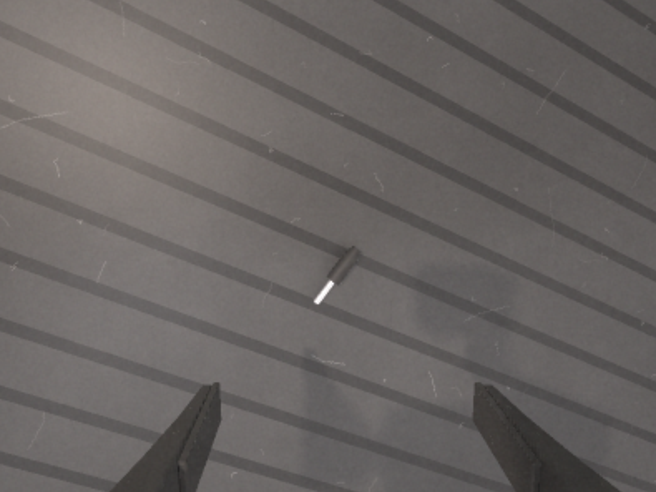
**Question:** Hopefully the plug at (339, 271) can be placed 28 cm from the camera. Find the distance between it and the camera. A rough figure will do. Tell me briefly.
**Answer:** Seen from the camera, the plug at (339, 271) lies at a depth of 25 cm.

